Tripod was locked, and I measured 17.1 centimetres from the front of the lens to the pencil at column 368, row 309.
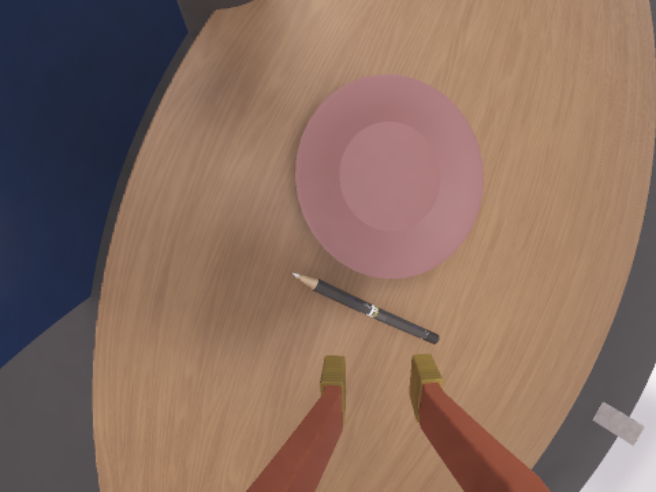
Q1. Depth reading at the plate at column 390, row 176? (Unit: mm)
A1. About 165 mm

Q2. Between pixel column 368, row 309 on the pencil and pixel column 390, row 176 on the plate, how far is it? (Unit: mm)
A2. About 74 mm

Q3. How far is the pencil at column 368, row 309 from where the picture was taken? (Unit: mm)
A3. 171 mm

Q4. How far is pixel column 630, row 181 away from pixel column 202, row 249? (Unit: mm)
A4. About 416 mm

